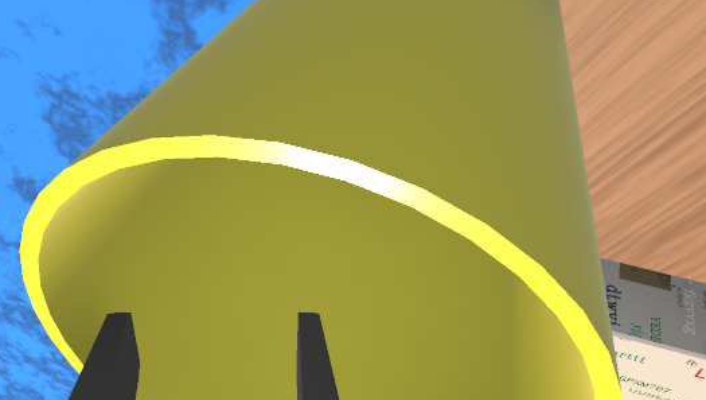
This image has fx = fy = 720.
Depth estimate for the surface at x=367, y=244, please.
I'd say 17.2cm.

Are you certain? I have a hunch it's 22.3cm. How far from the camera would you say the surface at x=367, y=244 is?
It's 17.2cm away.

